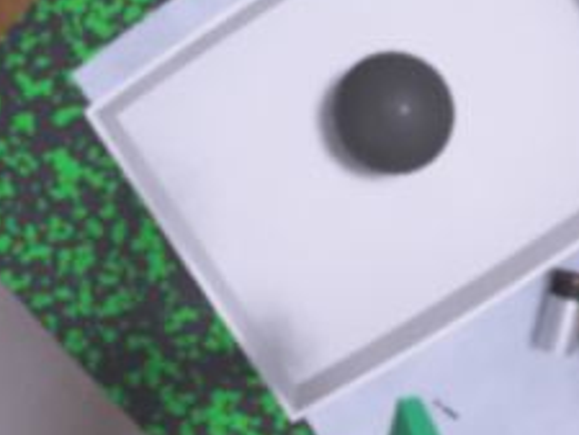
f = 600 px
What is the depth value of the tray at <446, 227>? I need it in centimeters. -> 35.9 cm.
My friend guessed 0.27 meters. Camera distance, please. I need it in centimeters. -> 35.9 cm.
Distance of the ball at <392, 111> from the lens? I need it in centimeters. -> 28.6 cm.
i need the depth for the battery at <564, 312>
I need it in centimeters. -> 34.2 cm.
